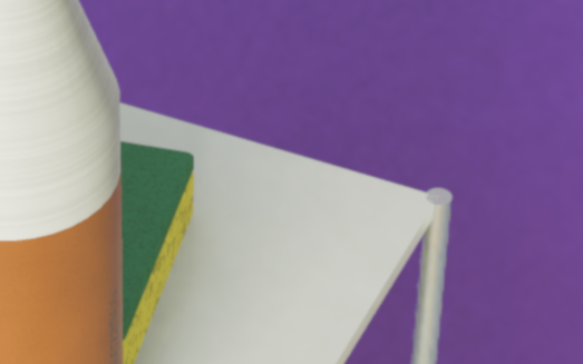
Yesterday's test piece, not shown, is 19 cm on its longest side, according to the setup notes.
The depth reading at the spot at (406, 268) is 151 cm.
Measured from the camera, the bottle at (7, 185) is 62 cm away.
